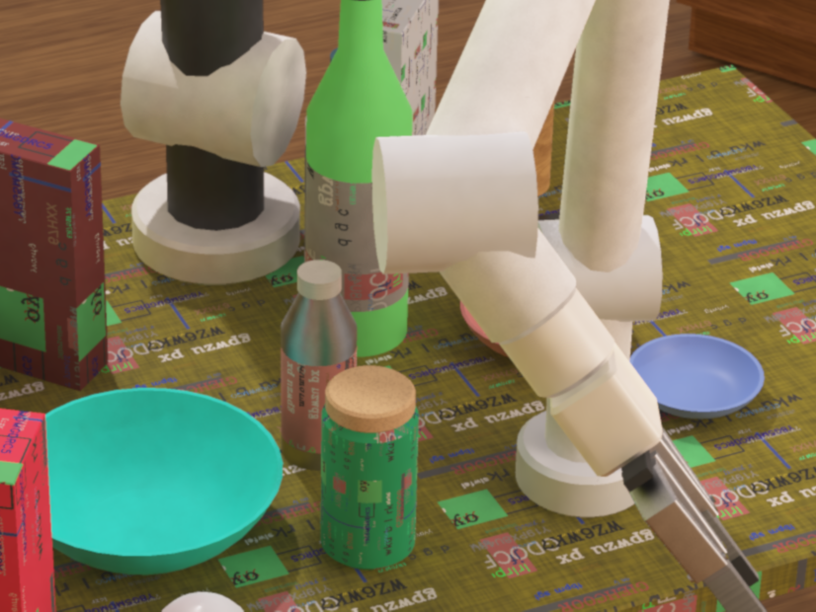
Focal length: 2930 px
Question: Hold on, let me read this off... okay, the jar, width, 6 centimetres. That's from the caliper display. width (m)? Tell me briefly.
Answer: 0.06 m

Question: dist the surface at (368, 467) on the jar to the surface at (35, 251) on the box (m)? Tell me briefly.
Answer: I get 0.31 m.

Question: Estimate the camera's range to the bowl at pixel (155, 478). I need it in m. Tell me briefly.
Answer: 1.96 m.

